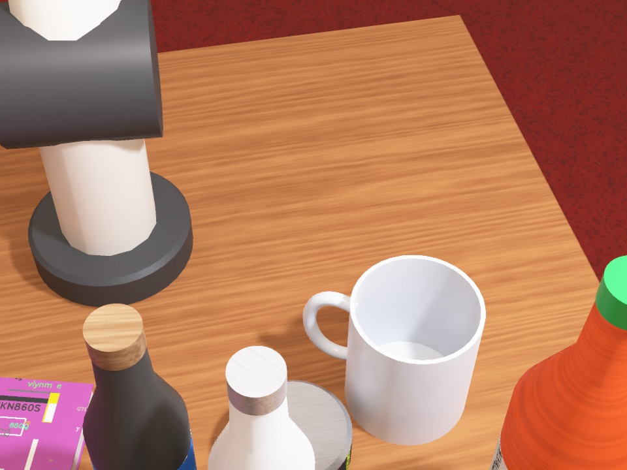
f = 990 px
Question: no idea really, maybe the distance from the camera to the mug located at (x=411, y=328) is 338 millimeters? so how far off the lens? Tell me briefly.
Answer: 762 millimeters or so.

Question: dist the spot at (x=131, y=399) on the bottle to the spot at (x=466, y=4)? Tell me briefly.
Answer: Close to 1814 millimeters.

